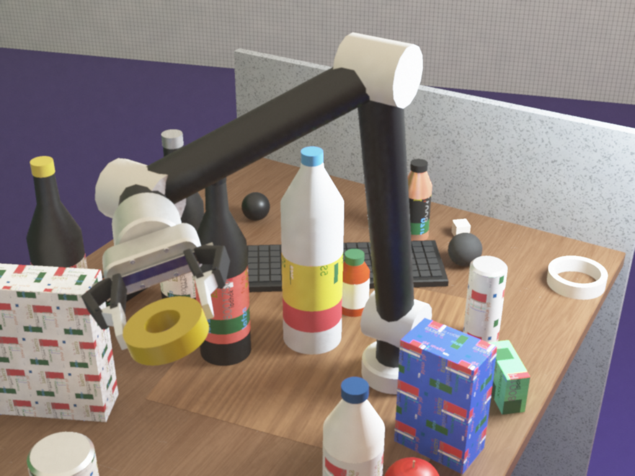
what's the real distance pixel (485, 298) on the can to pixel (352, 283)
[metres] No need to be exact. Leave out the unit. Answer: 0.21
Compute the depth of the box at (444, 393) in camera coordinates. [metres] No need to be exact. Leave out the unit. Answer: 1.11
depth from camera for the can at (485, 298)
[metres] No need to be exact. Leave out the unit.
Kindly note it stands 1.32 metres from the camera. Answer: 1.32
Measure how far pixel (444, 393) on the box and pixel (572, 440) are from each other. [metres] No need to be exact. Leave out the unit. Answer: 0.86
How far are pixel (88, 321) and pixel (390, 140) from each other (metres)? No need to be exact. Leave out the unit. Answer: 0.44
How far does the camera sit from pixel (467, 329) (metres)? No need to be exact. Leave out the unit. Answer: 1.36
